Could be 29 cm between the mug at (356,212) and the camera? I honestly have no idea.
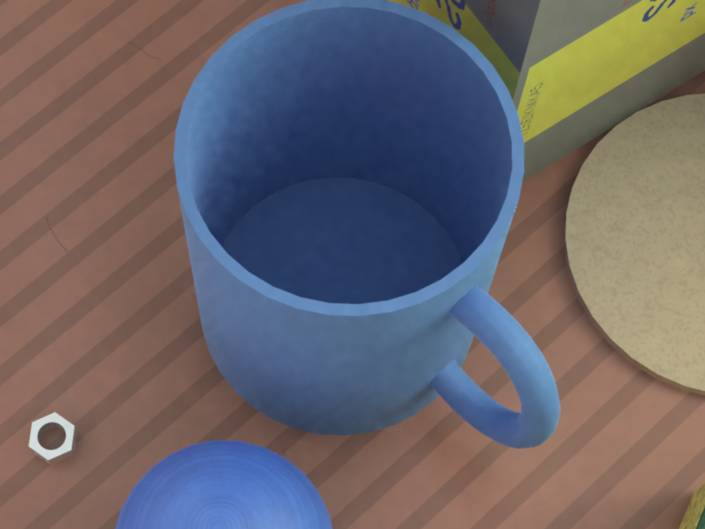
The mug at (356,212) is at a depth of 50.8 cm.
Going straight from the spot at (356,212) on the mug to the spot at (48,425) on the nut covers 11.7 cm.
